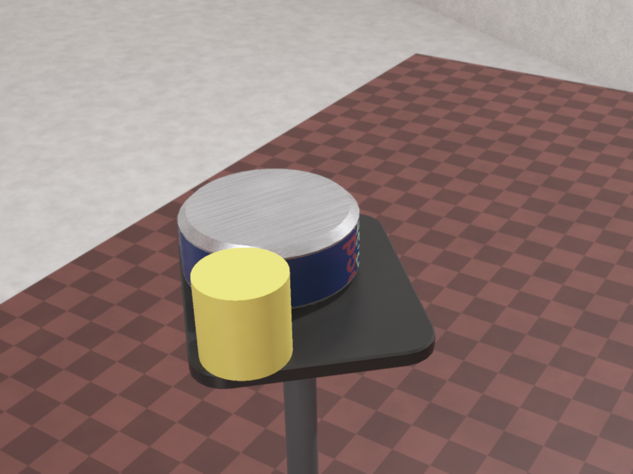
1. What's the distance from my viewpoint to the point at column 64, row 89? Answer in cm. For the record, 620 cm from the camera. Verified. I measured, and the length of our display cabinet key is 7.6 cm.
620 cm
